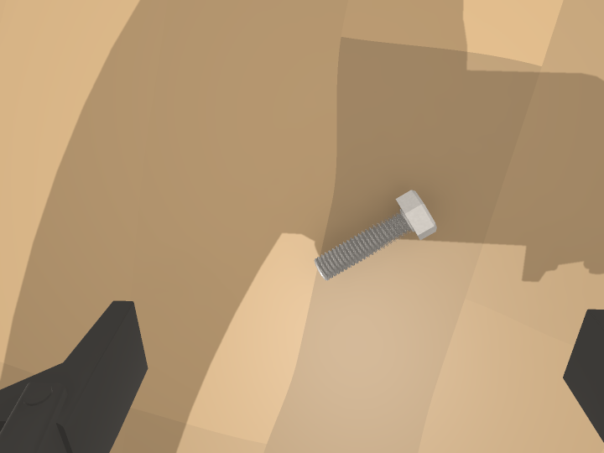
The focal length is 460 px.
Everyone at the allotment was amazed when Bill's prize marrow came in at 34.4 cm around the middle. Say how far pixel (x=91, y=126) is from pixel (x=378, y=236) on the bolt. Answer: 9.4 cm.
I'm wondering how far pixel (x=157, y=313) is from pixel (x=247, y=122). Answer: 7.1 cm.
